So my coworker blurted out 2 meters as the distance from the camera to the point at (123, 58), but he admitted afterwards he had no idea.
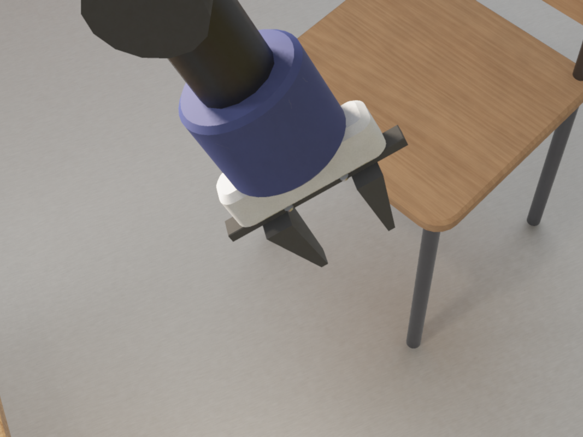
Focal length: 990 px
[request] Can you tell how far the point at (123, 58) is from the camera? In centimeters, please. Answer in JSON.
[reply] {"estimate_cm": 231}
